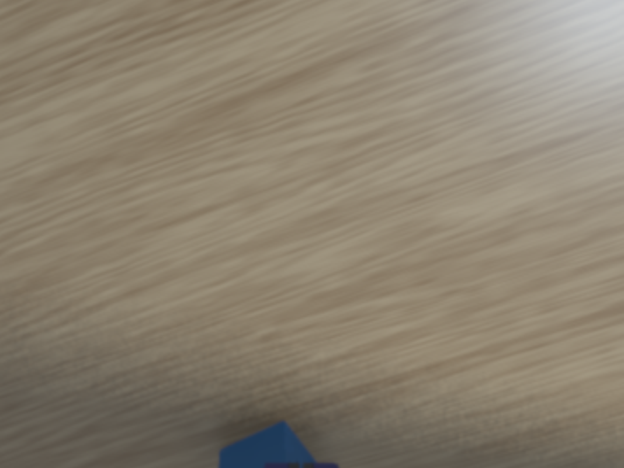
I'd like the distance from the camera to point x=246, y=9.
About 247 millimeters
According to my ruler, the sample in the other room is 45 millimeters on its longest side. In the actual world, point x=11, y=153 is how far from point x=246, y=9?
About 101 millimeters
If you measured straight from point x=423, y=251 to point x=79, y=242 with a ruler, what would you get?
About 133 millimeters
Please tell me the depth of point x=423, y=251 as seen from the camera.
About 295 millimeters
